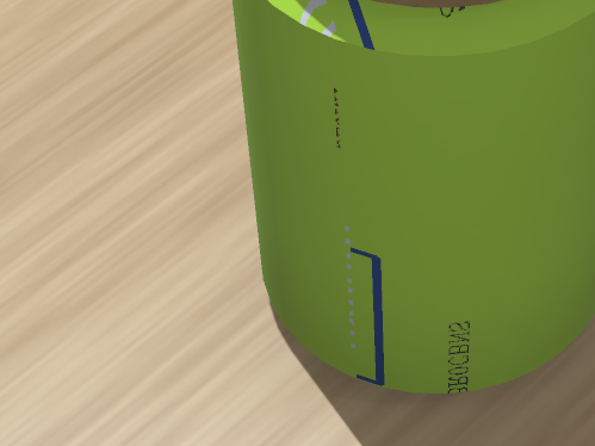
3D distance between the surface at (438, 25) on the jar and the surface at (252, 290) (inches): 4.1
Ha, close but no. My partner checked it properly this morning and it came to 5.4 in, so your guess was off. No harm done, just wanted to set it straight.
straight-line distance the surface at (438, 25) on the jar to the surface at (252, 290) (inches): 5.4
